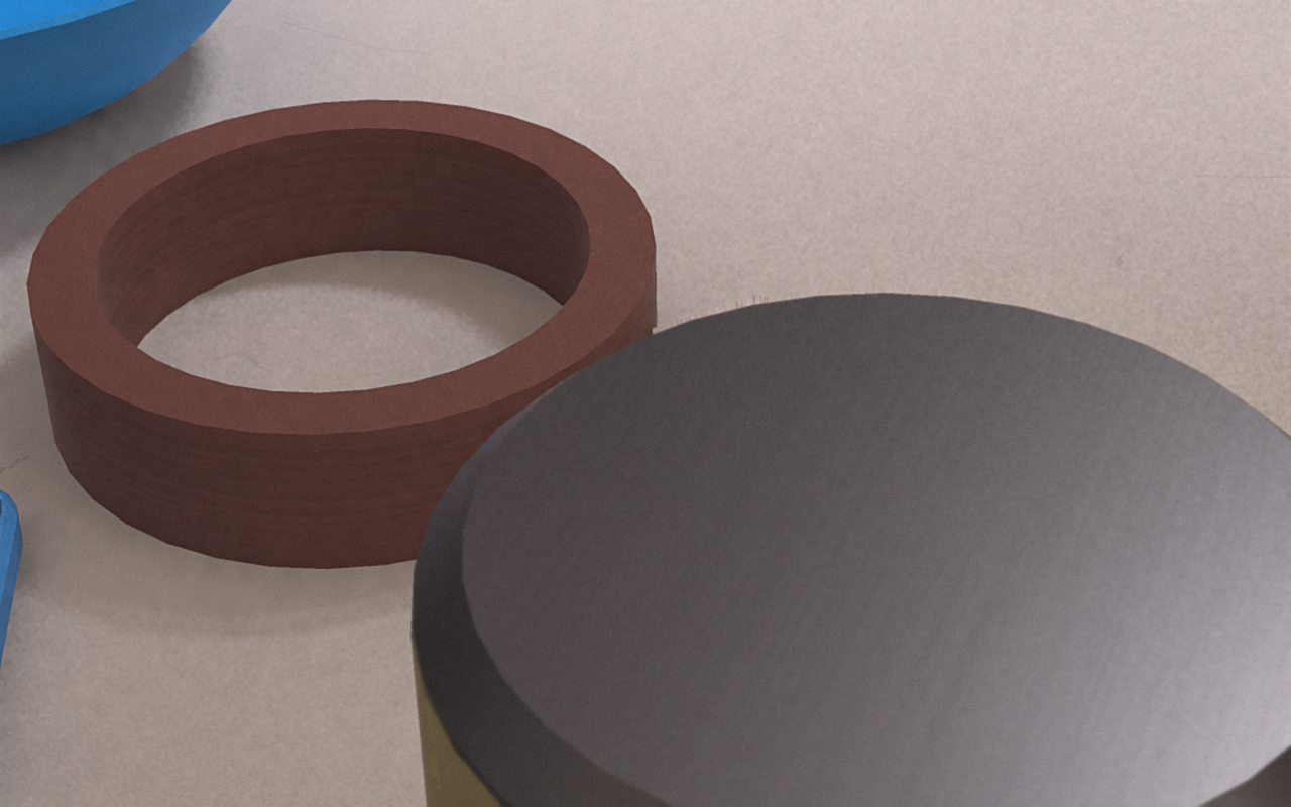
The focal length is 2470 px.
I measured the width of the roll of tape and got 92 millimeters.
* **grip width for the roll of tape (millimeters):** 92
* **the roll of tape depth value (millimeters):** 418
